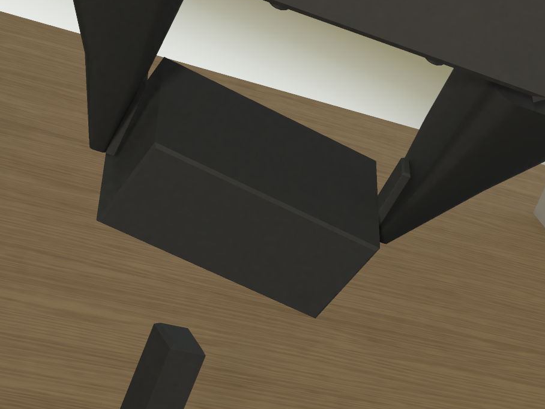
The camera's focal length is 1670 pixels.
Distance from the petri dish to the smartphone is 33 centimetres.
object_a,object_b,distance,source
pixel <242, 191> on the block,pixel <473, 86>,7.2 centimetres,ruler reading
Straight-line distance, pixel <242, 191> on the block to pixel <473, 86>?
7.2 centimetres.
